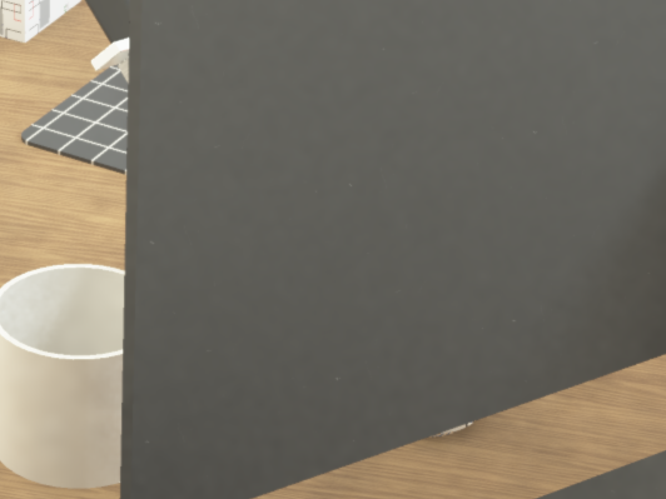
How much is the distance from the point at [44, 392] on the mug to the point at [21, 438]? Roughly 34 mm
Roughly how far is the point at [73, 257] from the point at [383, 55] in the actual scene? Roughly 533 mm
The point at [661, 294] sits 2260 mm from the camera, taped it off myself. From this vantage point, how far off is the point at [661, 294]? 2260 mm
